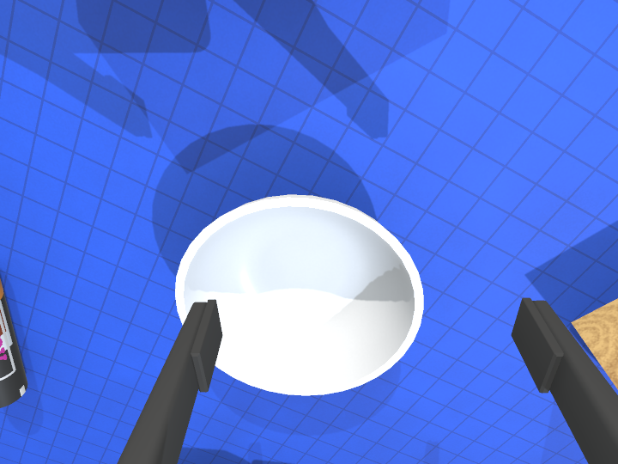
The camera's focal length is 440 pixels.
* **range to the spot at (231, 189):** 16 cm
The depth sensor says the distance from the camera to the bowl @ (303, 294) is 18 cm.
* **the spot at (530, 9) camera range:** 13 cm
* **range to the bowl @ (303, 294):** 18 cm
